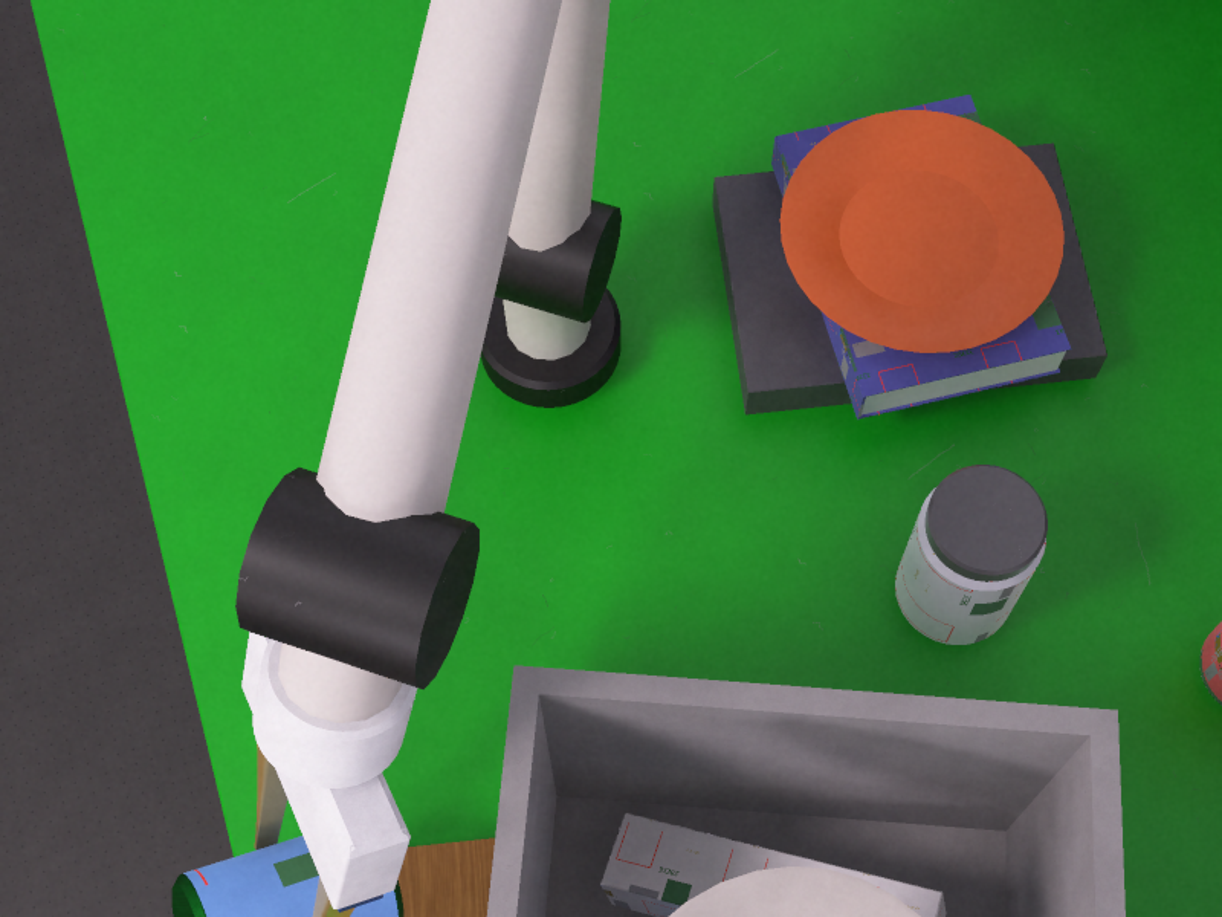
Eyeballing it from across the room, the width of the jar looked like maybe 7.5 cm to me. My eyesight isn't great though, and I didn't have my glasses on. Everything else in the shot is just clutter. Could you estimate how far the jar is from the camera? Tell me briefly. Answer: Its depth is about 100.9 cm.
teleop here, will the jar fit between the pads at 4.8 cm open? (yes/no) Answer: No
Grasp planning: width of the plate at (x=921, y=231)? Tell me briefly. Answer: I'd say 18.2 cm.
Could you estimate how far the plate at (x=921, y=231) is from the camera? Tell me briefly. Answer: Looks like 115.9 cm.
